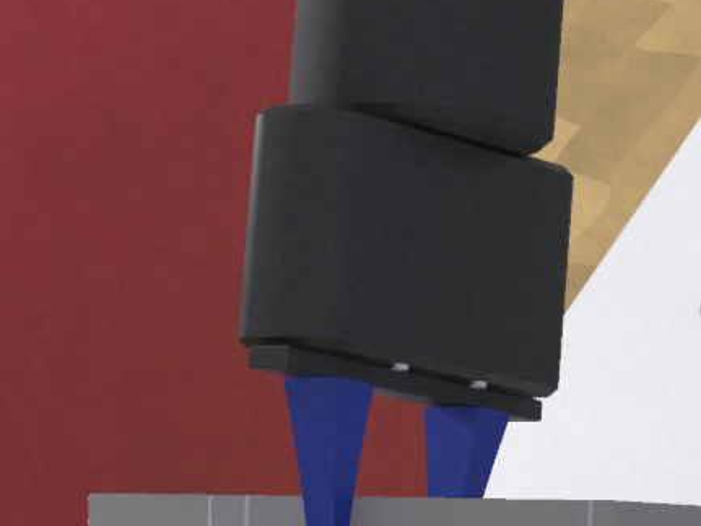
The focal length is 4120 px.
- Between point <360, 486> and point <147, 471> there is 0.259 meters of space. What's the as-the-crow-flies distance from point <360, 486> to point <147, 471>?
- 0.259 meters
